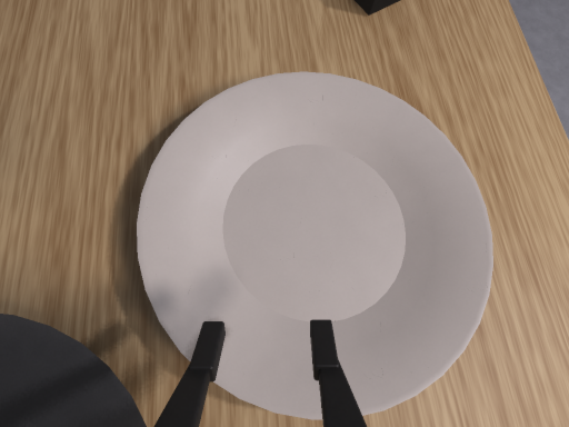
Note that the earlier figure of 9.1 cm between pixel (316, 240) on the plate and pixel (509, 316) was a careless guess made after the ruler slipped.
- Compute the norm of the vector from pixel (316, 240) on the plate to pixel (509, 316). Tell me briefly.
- Around 12.3 cm, point to point.
